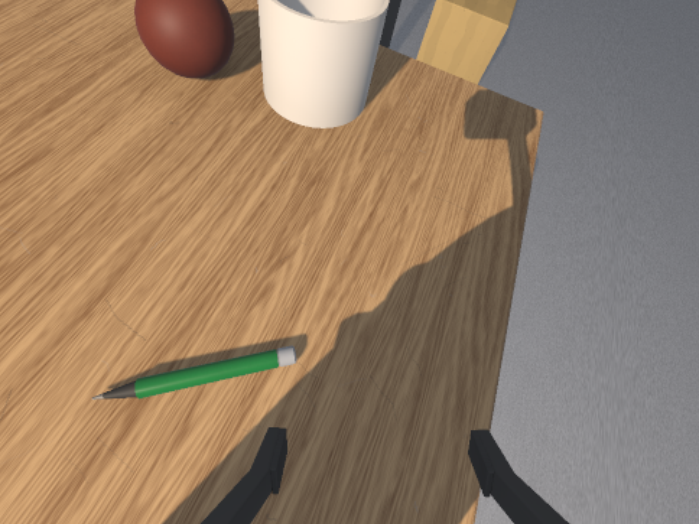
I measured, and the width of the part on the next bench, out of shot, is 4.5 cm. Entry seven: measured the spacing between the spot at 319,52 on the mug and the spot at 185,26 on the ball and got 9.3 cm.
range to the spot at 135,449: 16.2 cm
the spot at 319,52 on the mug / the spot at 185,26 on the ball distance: 9.3 cm
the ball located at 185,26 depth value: 22.8 cm
